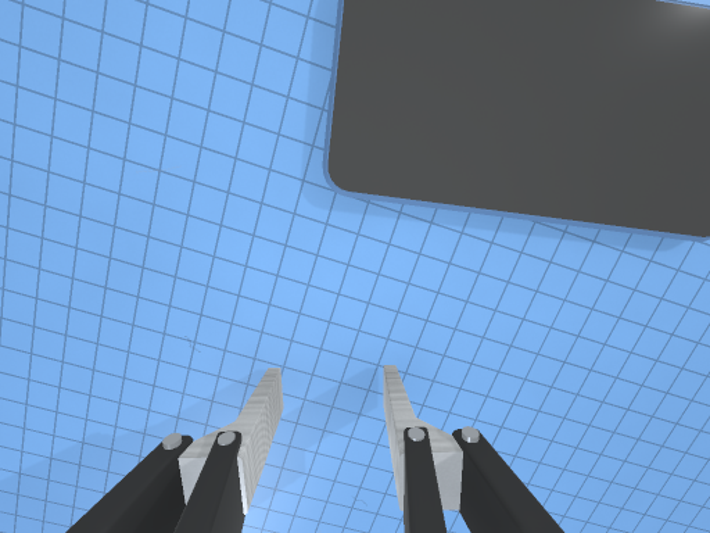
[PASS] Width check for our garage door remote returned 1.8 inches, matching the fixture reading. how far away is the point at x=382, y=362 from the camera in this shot The point at x=382, y=362 is at a depth of 5.2 inches.
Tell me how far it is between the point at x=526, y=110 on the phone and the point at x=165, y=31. Taking depth into account, the point at x=526, y=110 on the phone and the point at x=165, y=31 are 4.9 inches apart.
